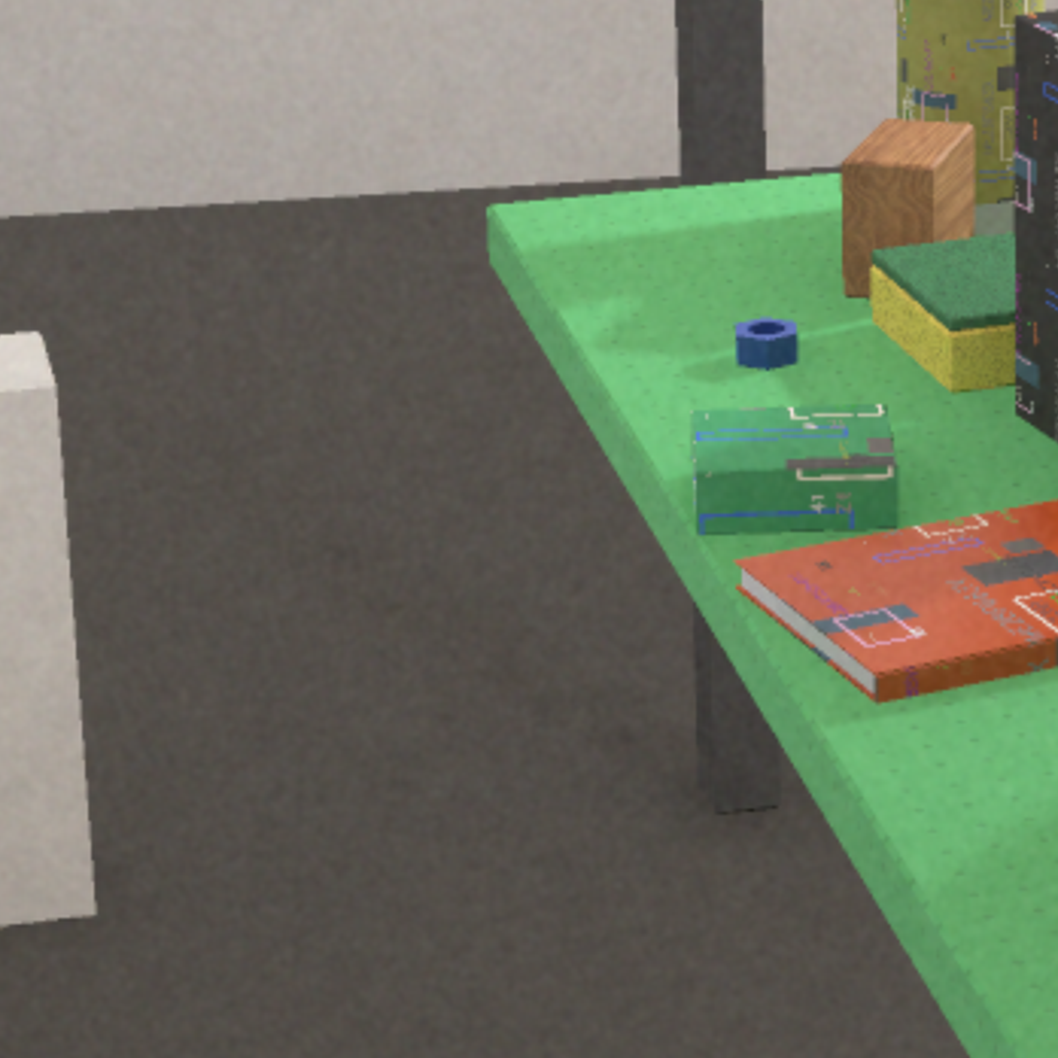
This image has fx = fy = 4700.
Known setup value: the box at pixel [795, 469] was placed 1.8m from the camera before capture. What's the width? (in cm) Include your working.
Distance from the camera ~ 180.0 cm (as stated)
Edges: (696, 473), (896, 465)
Span in pixels = sqrt((896 - 696)**2 + (473 - 465)**2) = 200 px
Actual span = distance from the camera * span in pixels / focal length = 180.0 * 200 / 4700 = 7.7 cm
